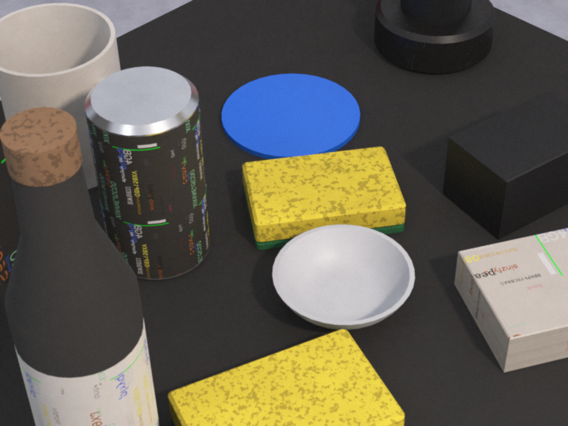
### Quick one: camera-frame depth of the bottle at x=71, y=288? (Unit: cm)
47.2 cm.

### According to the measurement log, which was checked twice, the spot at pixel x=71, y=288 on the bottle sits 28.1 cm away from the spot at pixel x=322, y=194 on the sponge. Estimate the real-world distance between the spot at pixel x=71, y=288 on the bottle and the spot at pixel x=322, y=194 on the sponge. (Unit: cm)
28.1 cm.

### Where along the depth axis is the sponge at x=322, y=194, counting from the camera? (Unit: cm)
72.4 cm.

